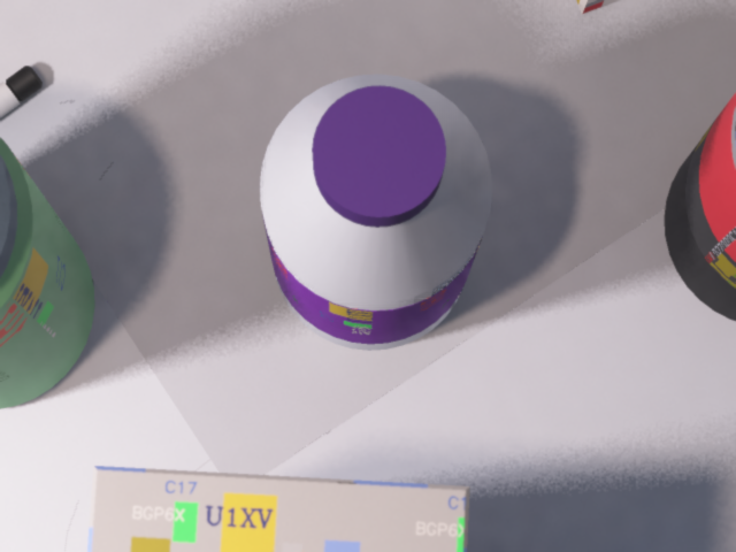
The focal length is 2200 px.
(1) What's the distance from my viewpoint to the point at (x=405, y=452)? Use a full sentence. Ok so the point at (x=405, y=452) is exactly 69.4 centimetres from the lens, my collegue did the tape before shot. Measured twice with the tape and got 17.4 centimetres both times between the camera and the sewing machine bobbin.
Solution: The z-distance from the camera to the point at (x=405, y=452) is 69.4 centimetres.
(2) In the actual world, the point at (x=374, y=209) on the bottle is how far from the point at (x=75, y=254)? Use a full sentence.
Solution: The direct distance between the point at (x=374, y=209) on the bottle and the point at (x=75, y=254) works out to 13.6 centimetres.
